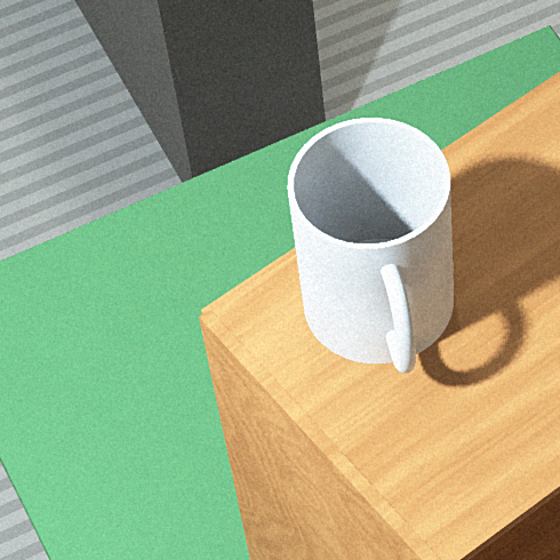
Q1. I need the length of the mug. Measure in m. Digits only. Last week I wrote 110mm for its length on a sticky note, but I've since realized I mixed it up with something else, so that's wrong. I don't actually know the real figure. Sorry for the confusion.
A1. 0.14

